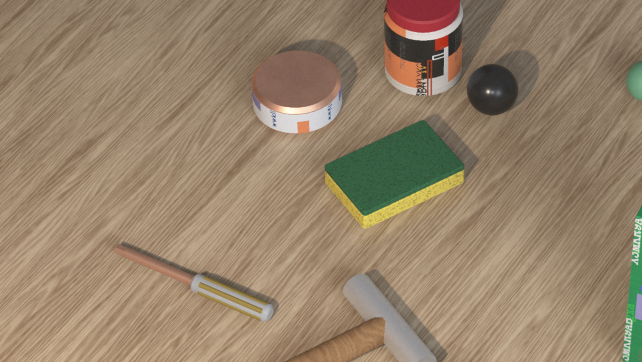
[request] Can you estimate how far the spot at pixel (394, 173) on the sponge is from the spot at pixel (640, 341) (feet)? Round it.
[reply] 1
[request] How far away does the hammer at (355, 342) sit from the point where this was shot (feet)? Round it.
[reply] 7
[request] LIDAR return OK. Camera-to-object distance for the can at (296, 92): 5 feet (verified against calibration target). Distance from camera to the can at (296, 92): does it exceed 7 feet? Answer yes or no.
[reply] no
